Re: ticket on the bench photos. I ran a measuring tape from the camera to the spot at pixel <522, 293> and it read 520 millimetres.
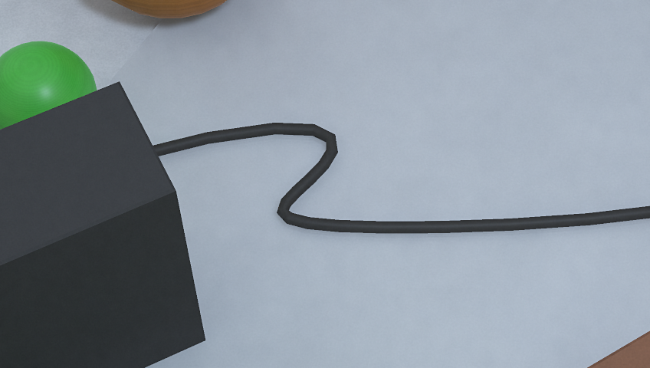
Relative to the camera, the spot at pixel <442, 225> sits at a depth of 529 millimetres.
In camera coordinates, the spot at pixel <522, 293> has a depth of 520 millimetres.
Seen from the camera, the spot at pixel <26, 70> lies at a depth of 522 millimetres.
